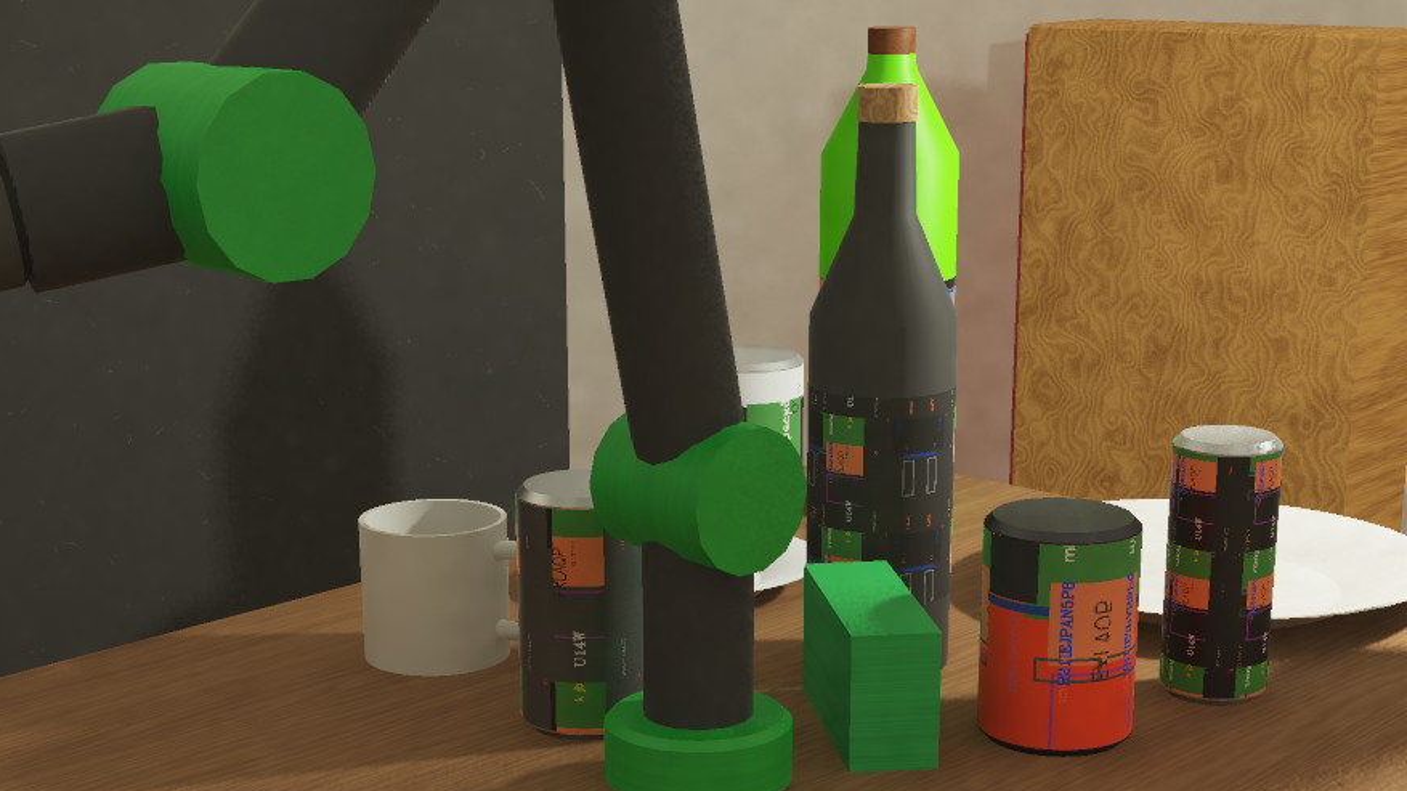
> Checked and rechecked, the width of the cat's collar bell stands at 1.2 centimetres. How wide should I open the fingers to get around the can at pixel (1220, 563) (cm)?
About 5.2 centimetres.
